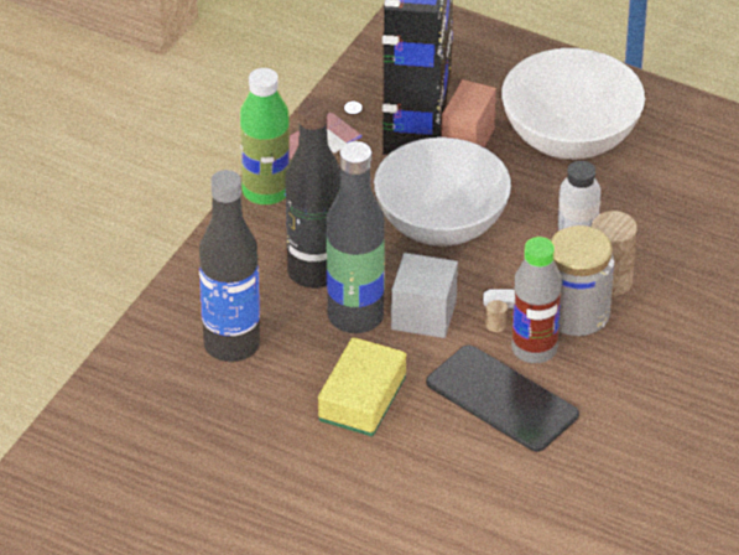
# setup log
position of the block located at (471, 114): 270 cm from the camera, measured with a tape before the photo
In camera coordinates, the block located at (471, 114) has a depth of 270 cm.
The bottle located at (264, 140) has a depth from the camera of 264 cm.
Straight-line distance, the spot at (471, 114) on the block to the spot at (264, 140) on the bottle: 18 cm.
